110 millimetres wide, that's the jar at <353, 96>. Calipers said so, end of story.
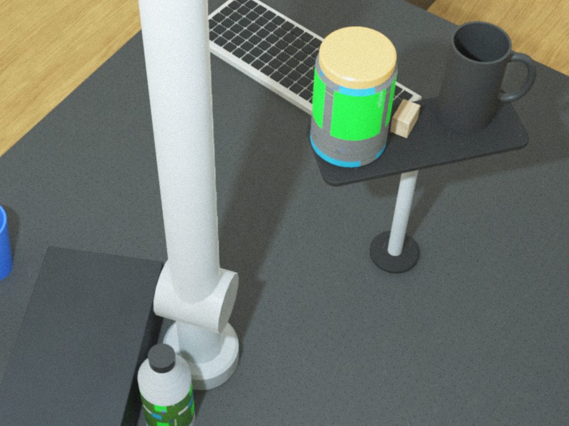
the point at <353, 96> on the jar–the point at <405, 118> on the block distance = 170 millimetres
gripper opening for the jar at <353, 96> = 110 millimetres
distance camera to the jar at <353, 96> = 1414 millimetres
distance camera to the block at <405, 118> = 1557 millimetres
